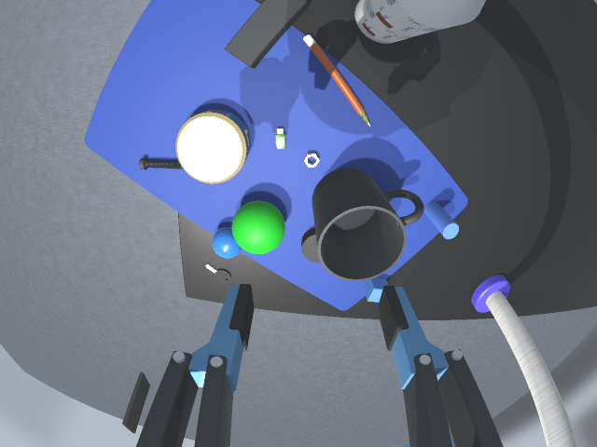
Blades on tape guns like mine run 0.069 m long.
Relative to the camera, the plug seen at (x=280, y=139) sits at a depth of 0.31 m.
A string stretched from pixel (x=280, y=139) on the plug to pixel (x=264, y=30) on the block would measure 0.13 m.
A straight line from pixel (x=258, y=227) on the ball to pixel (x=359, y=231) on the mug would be 0.14 m long.
